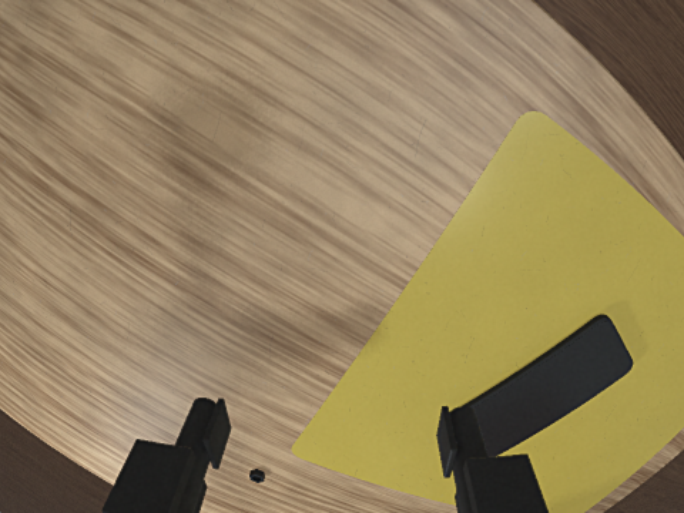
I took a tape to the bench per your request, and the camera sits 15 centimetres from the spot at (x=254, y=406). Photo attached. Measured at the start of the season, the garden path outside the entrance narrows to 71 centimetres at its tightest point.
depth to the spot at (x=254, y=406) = 15 centimetres
